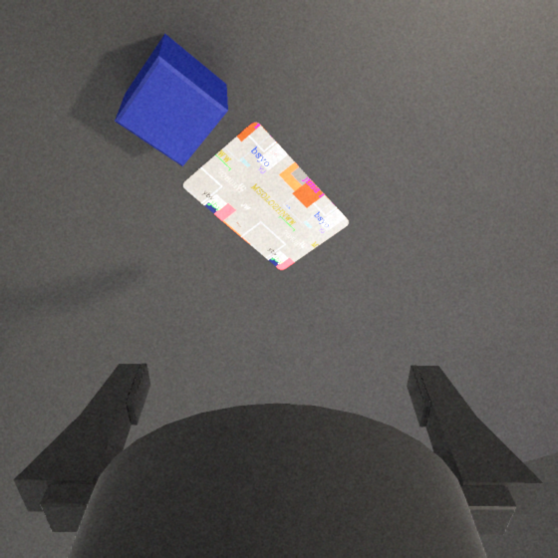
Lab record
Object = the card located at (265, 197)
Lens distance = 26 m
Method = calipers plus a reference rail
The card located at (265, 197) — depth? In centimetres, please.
That 26 m doesn't fit this picture. I'd estimate 26.1 cm.

